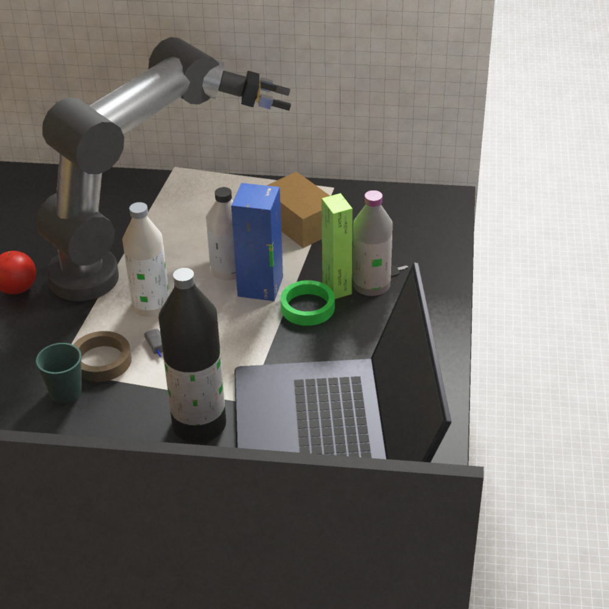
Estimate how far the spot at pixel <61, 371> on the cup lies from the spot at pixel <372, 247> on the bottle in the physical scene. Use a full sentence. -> The direct distance between the spot at pixel <372, 247> on the bottle and the spot at pixel <61, 371> on the cup works out to 58 cm.
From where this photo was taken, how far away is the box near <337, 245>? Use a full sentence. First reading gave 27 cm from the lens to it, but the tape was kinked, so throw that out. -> The box near <337, 245> has a depth from the camera of 215 cm.
